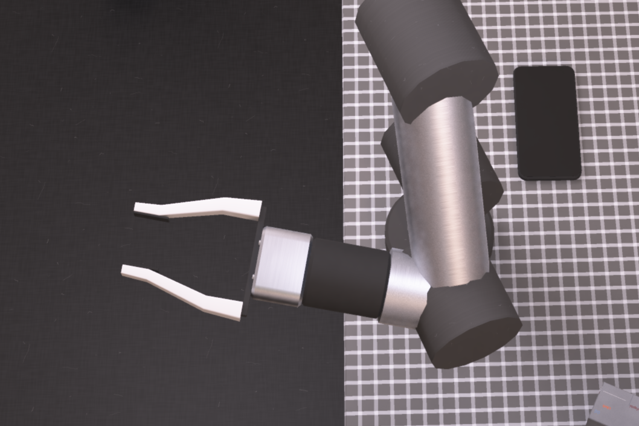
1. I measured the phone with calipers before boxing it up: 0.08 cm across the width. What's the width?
0.08 cm can't be right. It looks like about 0.08 m.
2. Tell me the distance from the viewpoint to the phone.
1.78 m
